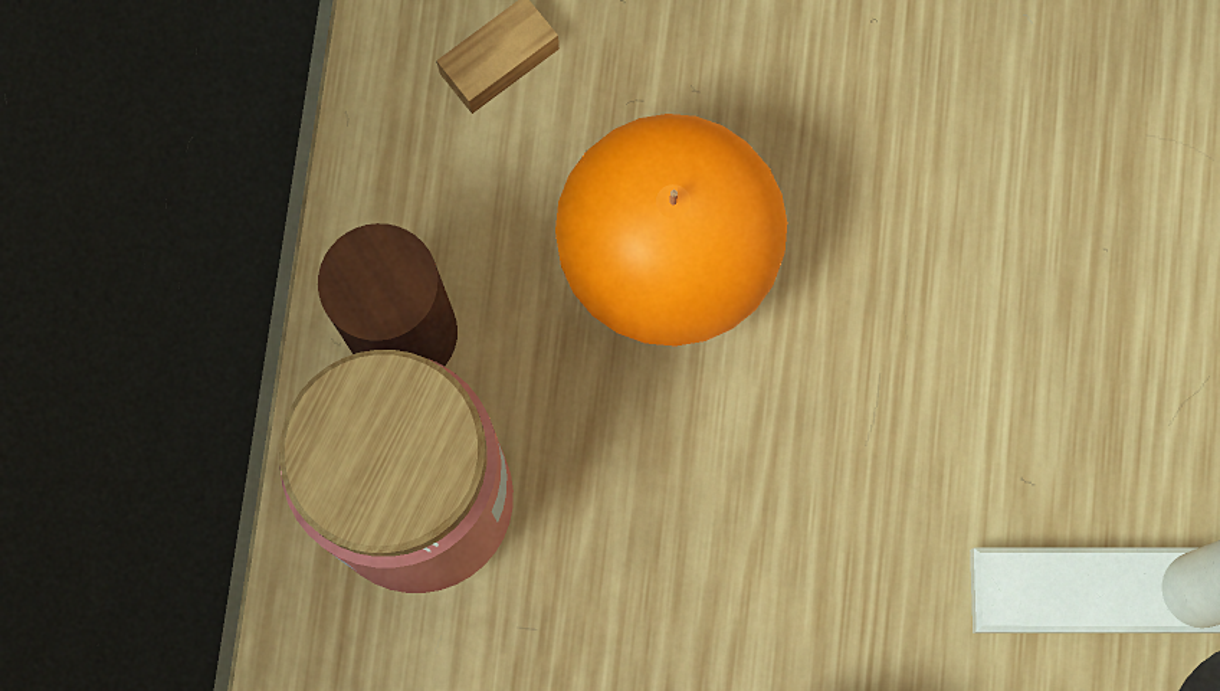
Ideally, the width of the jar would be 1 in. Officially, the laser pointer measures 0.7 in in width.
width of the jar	2.7 in.
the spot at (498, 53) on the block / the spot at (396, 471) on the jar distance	8 in.
